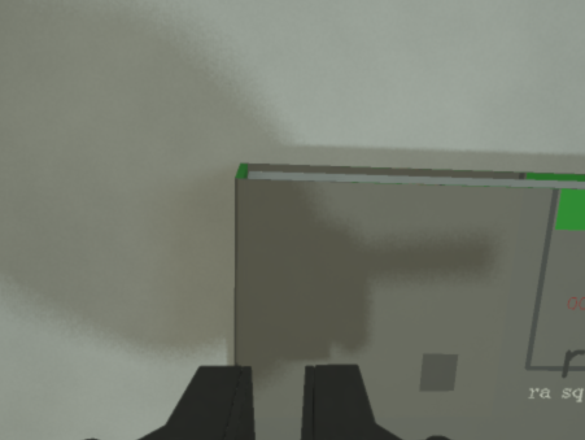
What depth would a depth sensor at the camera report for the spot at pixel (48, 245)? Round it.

The depth is 0.17 metres.

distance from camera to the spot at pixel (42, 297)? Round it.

That's 0.17 metres.

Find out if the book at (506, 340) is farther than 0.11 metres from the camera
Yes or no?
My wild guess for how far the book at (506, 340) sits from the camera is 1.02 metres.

yes

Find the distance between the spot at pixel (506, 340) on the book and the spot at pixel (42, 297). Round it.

roughly 0.13 metres

